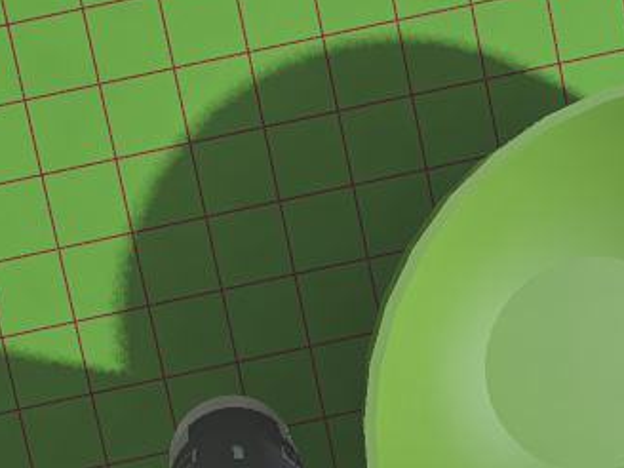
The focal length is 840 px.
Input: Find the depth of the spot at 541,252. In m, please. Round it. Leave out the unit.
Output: 0.3
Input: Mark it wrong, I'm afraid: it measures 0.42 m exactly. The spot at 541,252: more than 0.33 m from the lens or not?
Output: Yep
